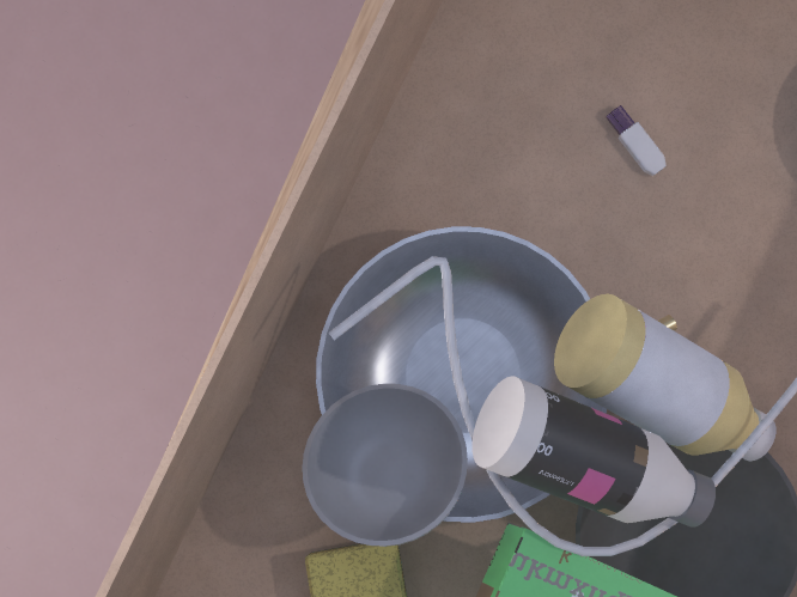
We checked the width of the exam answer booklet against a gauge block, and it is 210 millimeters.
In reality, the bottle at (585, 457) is 51 millimeters wide.
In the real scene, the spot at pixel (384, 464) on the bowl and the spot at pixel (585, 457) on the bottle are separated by 163 millimeters, point to point.
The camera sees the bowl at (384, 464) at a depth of 1105 millimeters.
